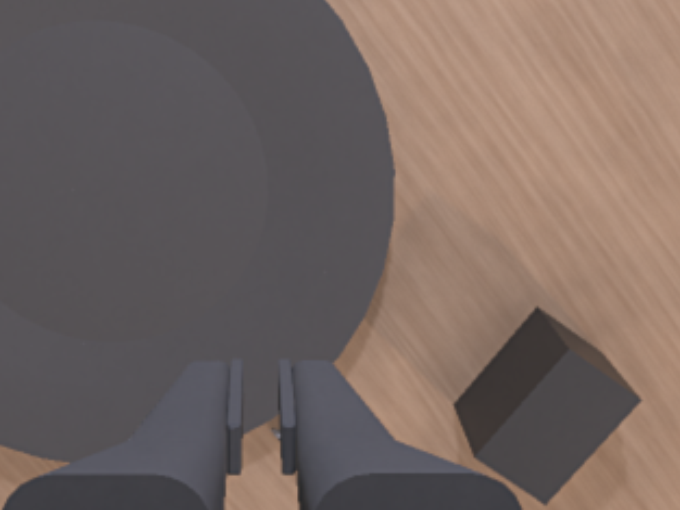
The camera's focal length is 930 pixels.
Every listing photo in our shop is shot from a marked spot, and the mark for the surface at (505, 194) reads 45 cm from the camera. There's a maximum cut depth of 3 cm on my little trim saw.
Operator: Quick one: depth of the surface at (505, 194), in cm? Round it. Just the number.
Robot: 45
